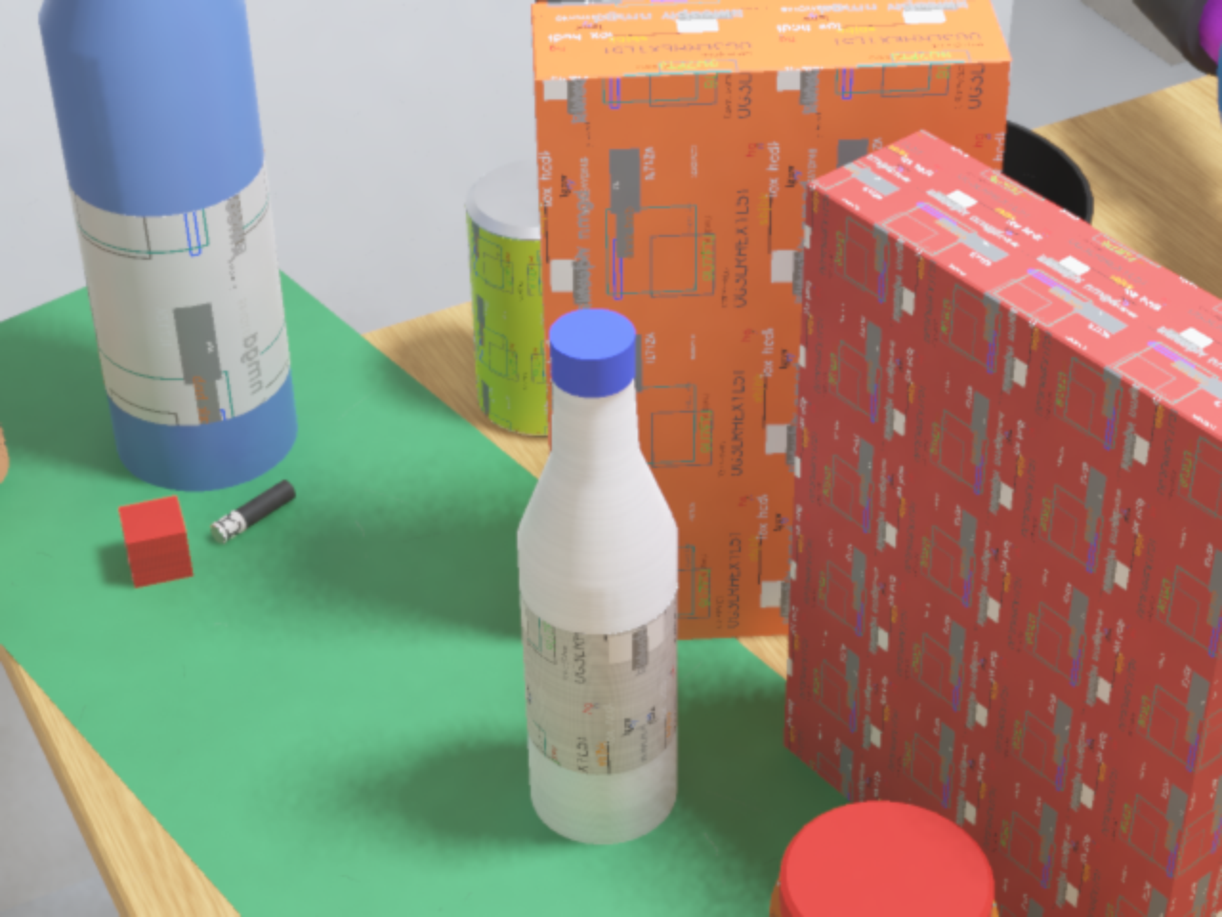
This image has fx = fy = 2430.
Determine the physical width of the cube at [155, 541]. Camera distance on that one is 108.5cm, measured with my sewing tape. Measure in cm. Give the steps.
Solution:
Distance from the camera = 108.5 cm (from the question)
Opposite edges: (127, 547), (185, 535)
Apparent span = √((185 - 127)² + (547 - 535)²) = 59 px
Physical span = distance from the camera × apparent span / focal length = 108.5 × 59 / 2430 = 2.6 cm
